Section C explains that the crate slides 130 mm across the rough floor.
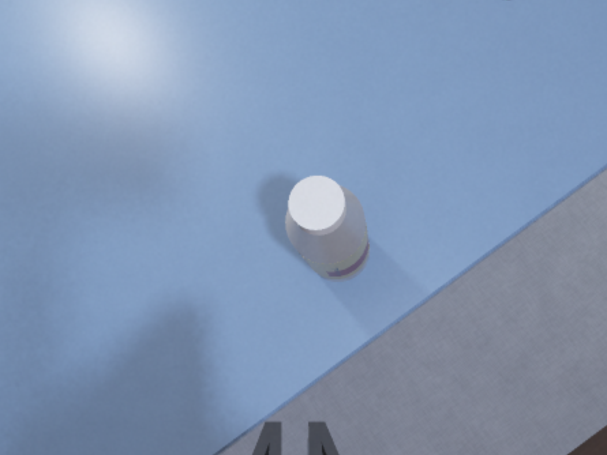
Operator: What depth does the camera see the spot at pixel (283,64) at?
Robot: 477 mm
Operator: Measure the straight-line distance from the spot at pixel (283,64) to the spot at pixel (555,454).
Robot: 868 mm
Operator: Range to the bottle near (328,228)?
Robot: 304 mm
